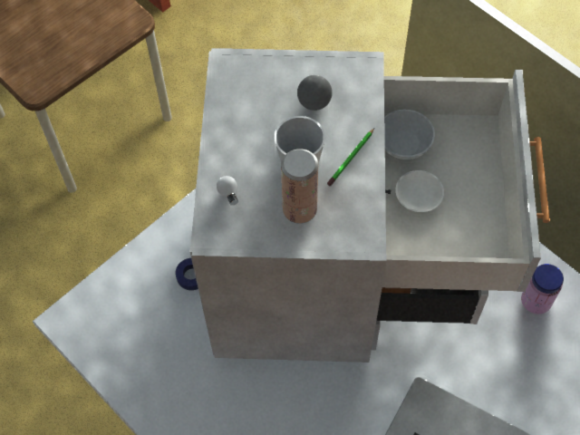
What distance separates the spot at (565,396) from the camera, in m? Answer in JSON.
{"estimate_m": 1.79}
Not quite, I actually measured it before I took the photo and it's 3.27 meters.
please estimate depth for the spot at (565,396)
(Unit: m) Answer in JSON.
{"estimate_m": 3.27}
